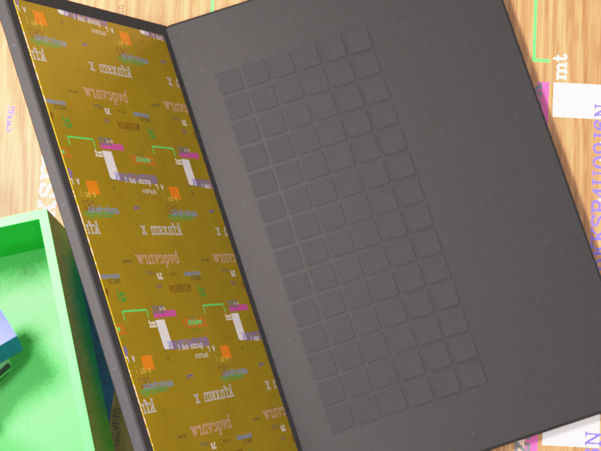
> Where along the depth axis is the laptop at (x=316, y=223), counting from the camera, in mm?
1194 mm
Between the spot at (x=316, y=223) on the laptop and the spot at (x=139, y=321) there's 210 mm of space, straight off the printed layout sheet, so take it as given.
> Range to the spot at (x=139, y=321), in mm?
1024 mm
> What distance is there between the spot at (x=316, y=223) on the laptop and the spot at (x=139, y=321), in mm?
210 mm
